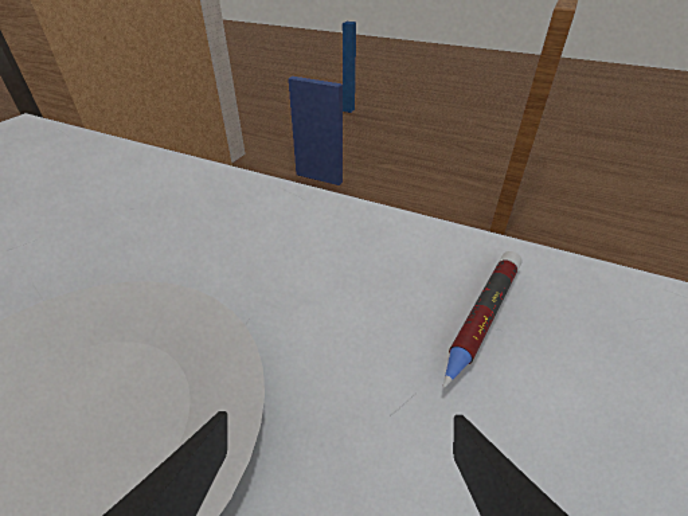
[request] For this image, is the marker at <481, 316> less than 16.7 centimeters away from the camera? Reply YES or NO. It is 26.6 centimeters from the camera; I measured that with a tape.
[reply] NO
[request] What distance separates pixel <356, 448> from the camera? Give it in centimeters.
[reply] 21.6
